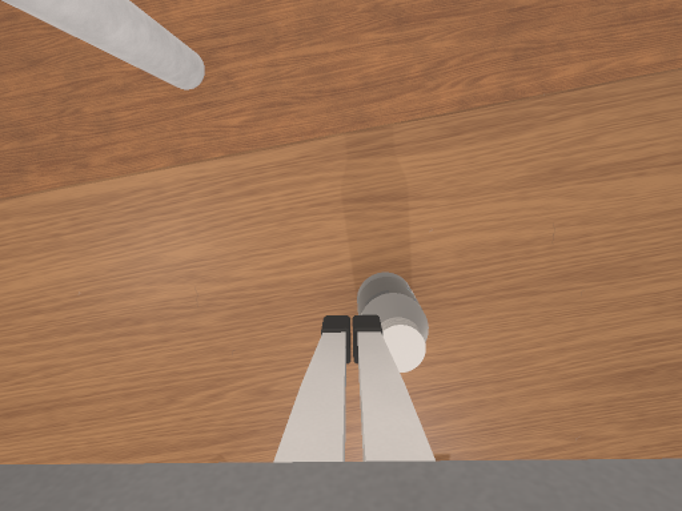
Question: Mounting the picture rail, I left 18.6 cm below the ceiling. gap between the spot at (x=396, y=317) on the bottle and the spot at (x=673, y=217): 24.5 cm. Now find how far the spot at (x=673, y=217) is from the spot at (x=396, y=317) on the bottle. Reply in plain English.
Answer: Taking depth into account, the spot at (x=396, y=317) on the bottle and the spot at (x=673, y=217) are 24.5 cm apart.

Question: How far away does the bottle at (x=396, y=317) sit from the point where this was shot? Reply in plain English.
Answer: The bottle at (x=396, y=317) is at a depth of 26.1 cm.

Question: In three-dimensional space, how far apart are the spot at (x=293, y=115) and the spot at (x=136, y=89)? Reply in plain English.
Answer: The 3D distance between the spot at (x=293, y=115) and the spot at (x=136, y=89) comes to 37.4 cm.

